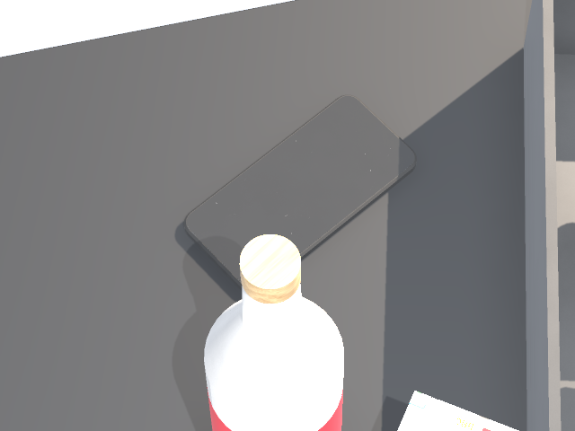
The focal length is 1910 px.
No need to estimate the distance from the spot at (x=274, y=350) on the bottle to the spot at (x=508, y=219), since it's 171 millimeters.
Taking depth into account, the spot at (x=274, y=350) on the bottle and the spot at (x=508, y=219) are 171 millimeters apart.
